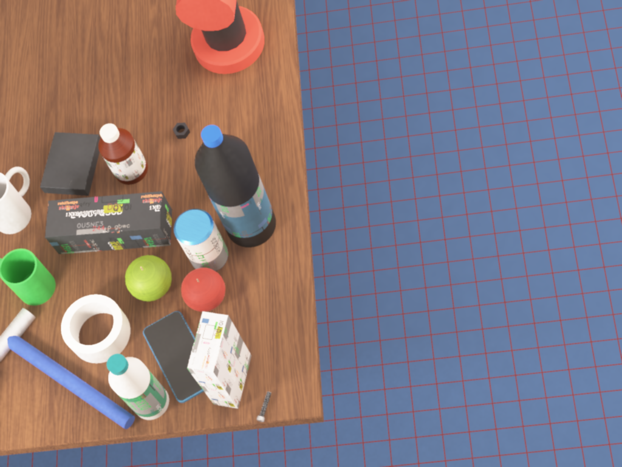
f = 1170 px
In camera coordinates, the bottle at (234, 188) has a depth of 1.81 m.
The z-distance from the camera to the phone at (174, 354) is 1.93 m.
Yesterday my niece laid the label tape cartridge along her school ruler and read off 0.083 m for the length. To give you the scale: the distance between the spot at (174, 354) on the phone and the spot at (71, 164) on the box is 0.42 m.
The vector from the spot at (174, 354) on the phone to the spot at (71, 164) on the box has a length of 0.42 m.
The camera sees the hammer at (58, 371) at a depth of 1.94 m.
